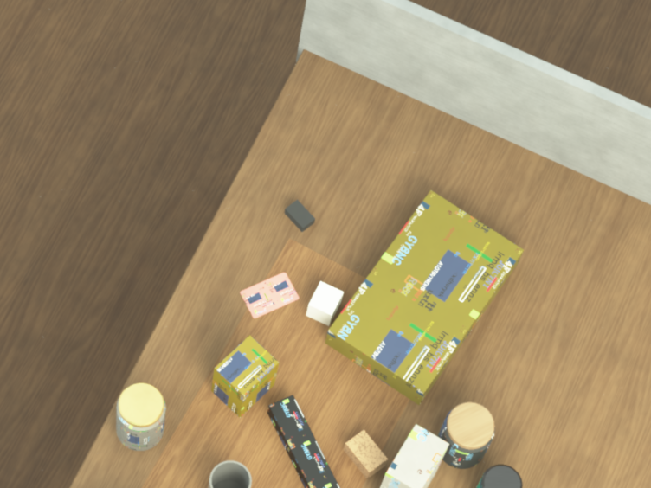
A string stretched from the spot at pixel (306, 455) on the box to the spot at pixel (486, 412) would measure 0.3 meters.
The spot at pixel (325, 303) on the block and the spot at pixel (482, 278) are 0.27 meters apart.
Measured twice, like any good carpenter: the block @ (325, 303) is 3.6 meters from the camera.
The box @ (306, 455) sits 3.51 meters from the camera.
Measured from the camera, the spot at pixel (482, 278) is 3.63 meters away.
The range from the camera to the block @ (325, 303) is 3.6 meters.
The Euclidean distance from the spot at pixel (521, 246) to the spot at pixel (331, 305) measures 0.37 meters.
